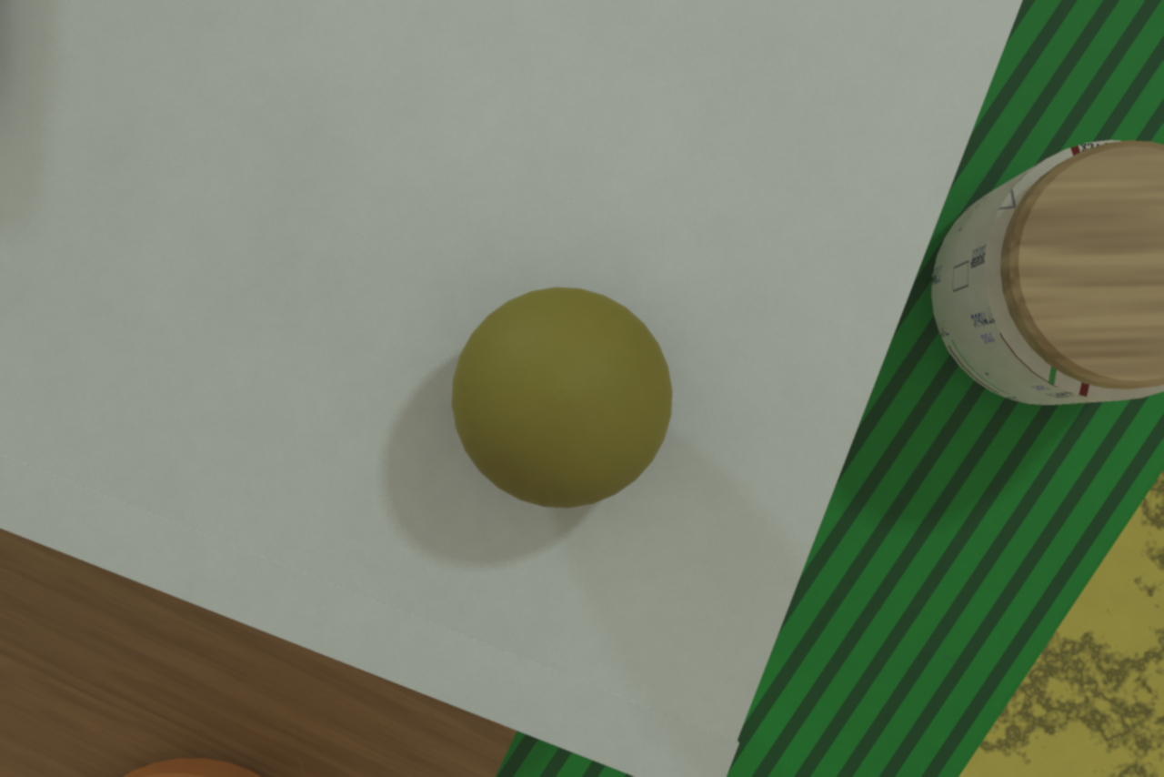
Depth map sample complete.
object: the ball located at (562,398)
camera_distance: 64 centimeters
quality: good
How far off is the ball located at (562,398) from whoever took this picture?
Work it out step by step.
Depth = 64.0 cm (your figure)
No estimate is needed, so the answer is 64.0 cm.
